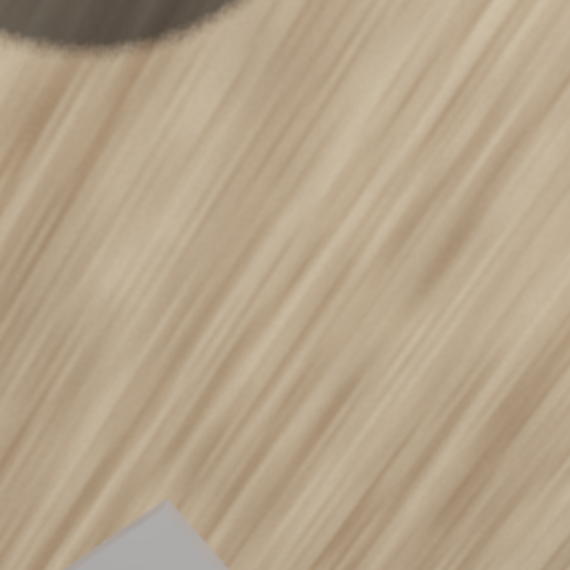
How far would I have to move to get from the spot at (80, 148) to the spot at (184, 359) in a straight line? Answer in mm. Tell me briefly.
Roughly 43 millimetres in a straight line.
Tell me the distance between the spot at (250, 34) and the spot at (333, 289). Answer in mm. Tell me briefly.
It comes to 48 millimetres.
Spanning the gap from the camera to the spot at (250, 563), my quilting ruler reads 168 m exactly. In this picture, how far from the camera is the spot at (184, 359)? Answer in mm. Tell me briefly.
It's roughly 159 millimetres from the lens.
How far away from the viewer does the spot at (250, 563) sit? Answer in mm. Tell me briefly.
It looks closer to 168 millimetres, so I'd double-check that 168 m.
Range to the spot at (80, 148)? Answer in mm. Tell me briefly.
I'd say 150 millimetres.
